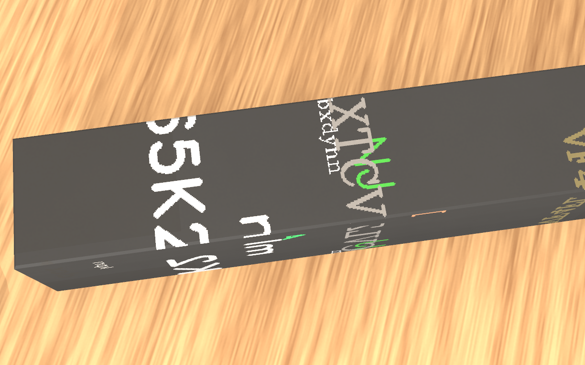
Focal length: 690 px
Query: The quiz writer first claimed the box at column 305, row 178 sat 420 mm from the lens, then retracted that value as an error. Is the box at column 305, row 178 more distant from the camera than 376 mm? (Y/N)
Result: N
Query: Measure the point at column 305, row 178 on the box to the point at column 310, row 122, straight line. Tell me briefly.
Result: 19 mm
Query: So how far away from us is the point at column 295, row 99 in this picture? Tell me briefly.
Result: Close to 265 mm.
